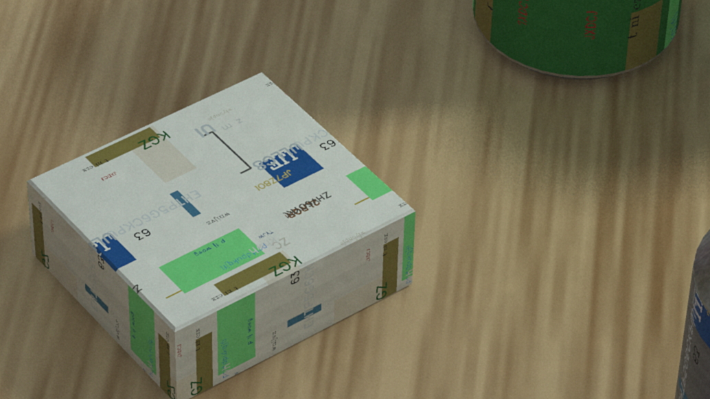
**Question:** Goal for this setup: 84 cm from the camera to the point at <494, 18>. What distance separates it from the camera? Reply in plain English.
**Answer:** The depth is 92 cm.

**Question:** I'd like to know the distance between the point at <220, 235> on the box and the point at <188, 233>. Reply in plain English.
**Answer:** 0.9 cm or so.

